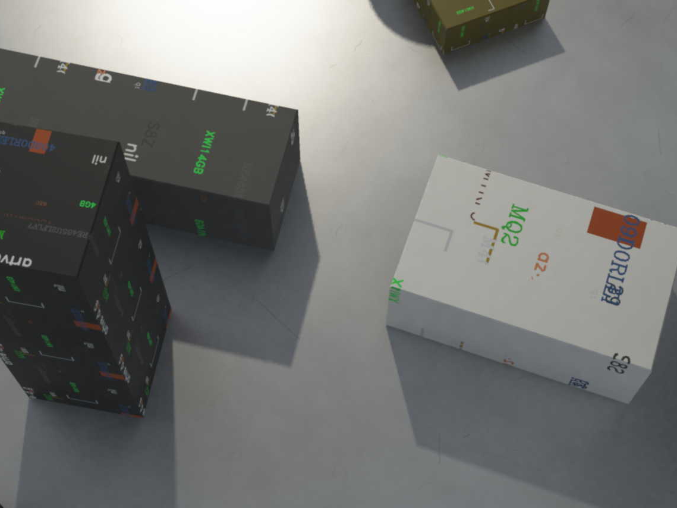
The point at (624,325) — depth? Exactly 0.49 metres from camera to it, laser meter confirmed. 0.49 metres
